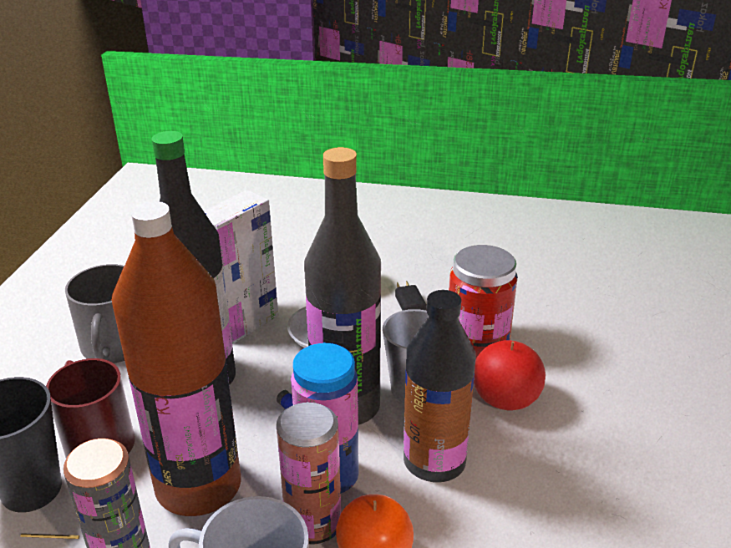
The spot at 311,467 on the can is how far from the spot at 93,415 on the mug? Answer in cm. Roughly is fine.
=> approximately 24 cm
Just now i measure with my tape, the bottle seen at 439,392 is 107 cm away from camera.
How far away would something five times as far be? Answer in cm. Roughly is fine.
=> 535 cm
